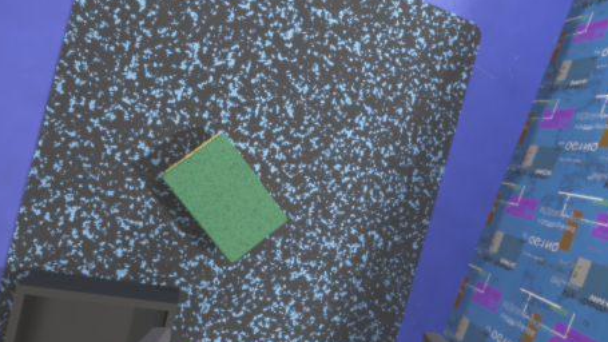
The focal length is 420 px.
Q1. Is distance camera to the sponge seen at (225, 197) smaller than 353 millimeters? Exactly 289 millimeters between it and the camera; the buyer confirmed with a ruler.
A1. Yes.

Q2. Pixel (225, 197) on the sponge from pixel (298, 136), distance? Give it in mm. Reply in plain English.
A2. I get 79 millimeters.

